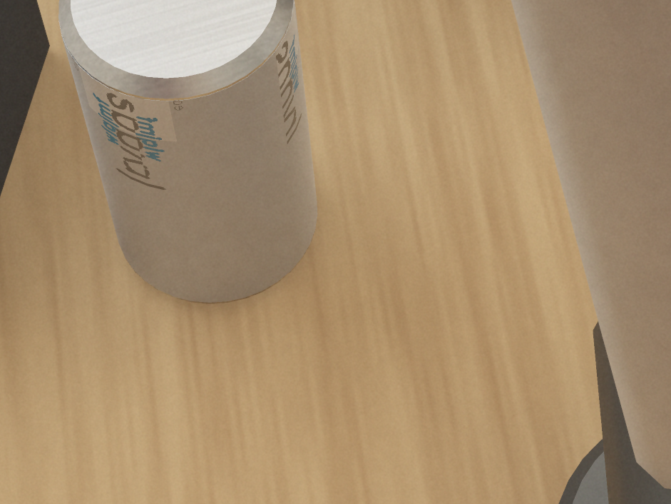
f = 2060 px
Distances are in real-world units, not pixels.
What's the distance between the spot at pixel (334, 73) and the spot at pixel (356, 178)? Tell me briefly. It's about 43 mm.
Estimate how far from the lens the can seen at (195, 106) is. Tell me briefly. The camera is 561 mm from the can seen at (195, 106).
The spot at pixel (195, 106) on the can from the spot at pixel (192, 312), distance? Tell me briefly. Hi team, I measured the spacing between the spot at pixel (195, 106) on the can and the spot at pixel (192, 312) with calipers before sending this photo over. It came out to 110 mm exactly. 110 mm
